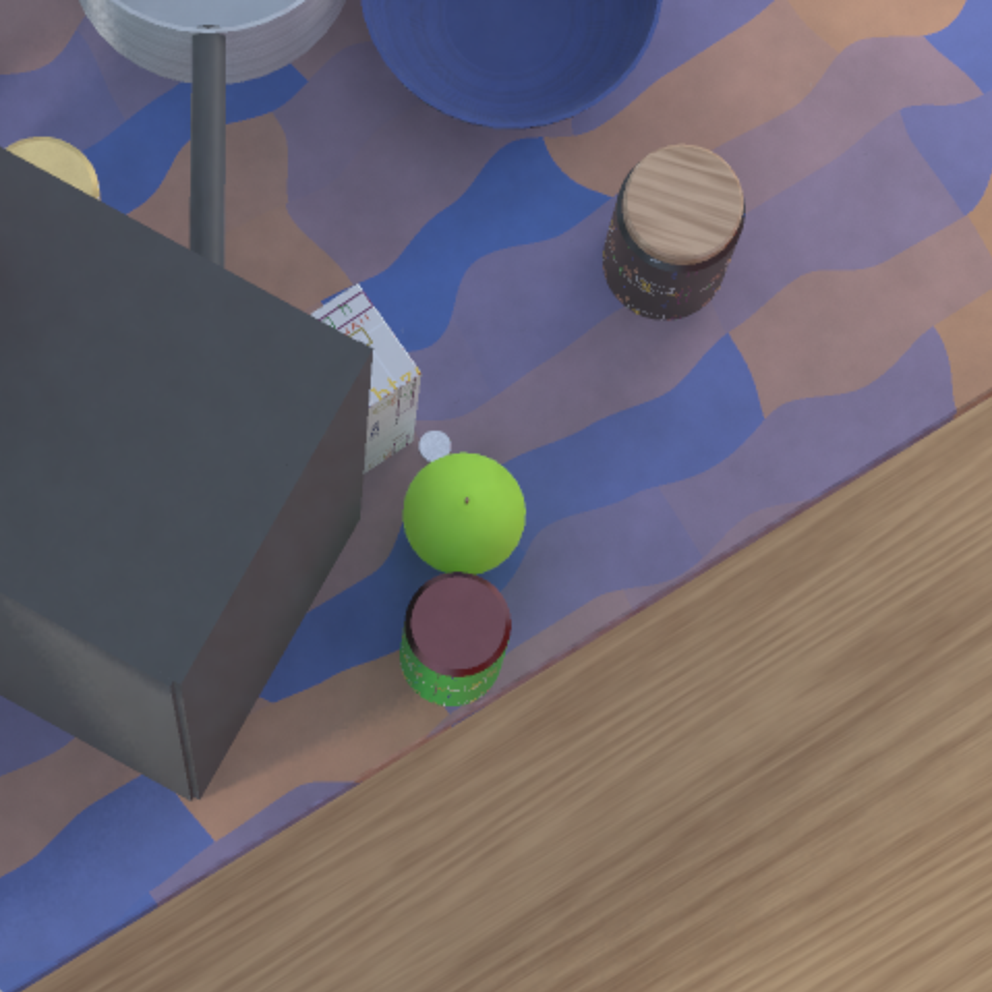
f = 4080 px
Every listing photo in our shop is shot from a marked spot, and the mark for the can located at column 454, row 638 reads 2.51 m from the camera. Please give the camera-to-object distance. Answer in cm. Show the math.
Distance from the camera = 251.0 cm (given)
No estimate is needed, so the answer is 251.0 cm.
